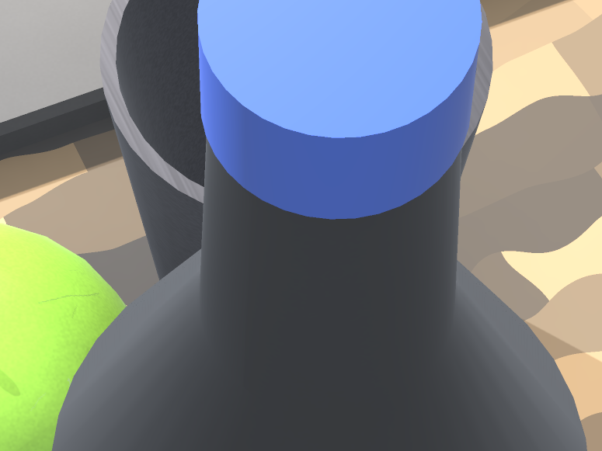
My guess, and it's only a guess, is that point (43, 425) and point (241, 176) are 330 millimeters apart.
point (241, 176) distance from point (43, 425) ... 236 millimeters
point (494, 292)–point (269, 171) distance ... 327 millimeters
